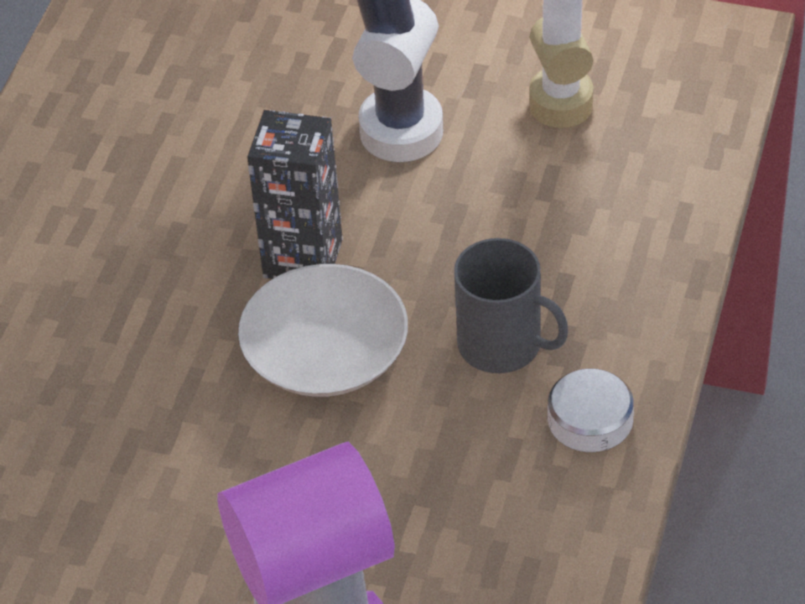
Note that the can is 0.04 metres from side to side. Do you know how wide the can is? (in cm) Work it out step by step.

True span ≈ 4.0 cm, as given
So the width is 4.0 cm.
